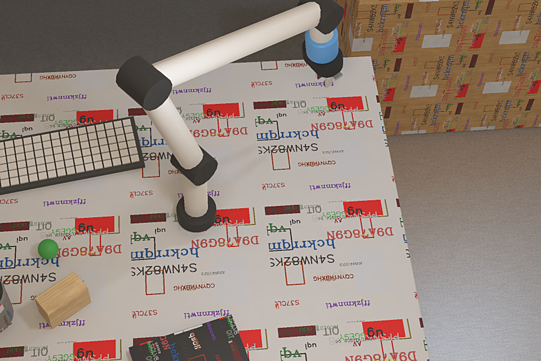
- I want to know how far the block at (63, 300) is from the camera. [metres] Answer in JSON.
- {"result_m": 1.86}
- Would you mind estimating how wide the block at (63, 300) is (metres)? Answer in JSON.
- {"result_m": 0.07}
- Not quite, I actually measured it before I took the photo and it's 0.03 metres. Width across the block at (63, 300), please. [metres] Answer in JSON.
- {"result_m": 0.03}
